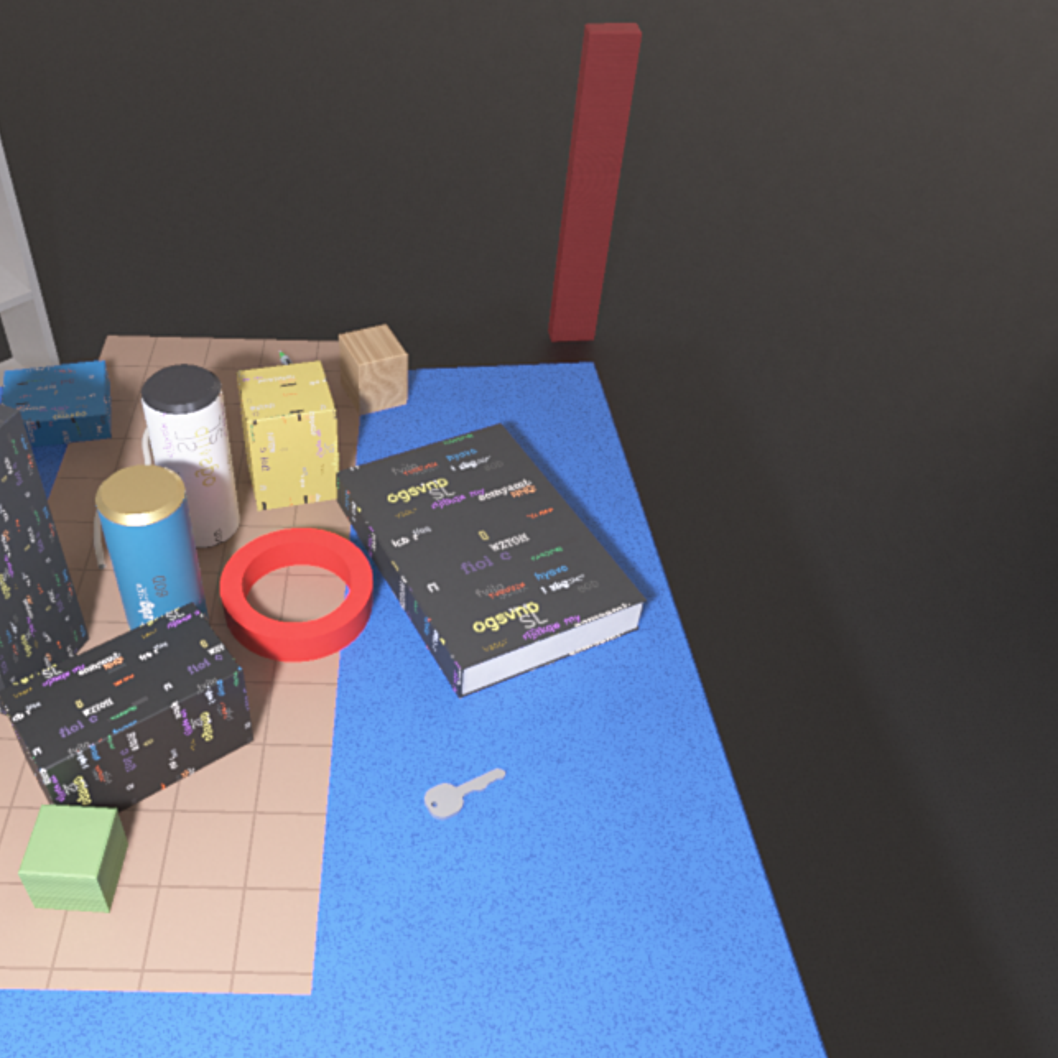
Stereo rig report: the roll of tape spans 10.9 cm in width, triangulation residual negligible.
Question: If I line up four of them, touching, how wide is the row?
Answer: That would be 43.6 cm.

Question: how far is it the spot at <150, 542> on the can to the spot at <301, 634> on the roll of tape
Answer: The straight-line distance between the spot at <150, 542> on the can and the spot at <301, 634> on the roll of tape is 13.2 cm.

